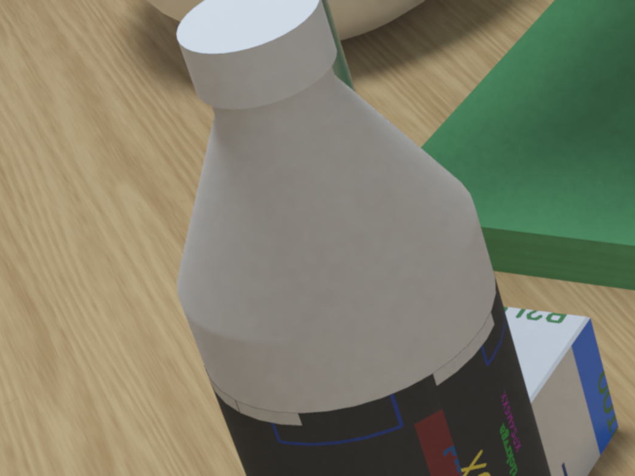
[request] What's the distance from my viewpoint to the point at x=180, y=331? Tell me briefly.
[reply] 68.6 centimetres or so.
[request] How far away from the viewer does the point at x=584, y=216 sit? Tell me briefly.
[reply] Roughly 64.5 centimetres.
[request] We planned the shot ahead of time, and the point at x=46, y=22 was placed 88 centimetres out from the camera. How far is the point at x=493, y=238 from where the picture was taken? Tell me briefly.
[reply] 63 centimetres.
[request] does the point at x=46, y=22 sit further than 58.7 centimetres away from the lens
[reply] Yes
